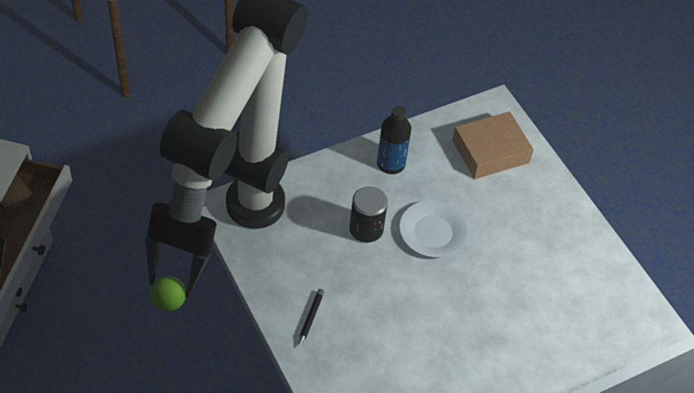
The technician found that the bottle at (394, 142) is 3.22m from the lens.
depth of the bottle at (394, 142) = 3.22m
